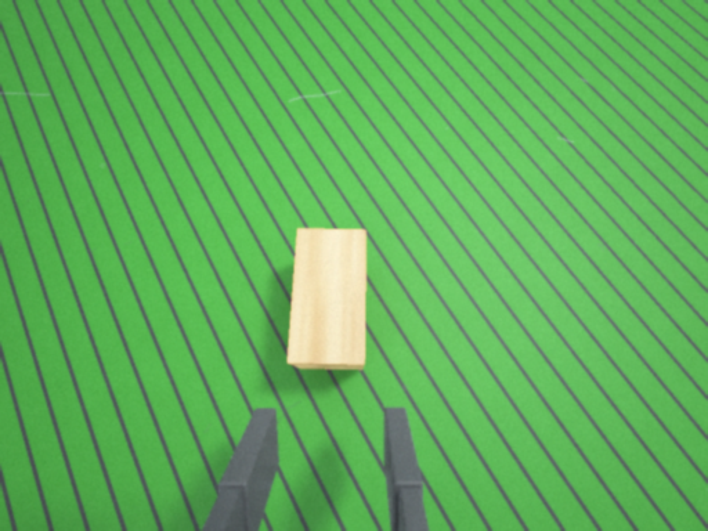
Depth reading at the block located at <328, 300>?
14.8 centimeters
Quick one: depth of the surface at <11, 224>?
19.8 centimeters
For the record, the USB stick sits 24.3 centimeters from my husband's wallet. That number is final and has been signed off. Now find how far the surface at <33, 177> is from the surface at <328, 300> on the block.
18.9 centimeters
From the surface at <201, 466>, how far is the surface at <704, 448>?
22 centimeters
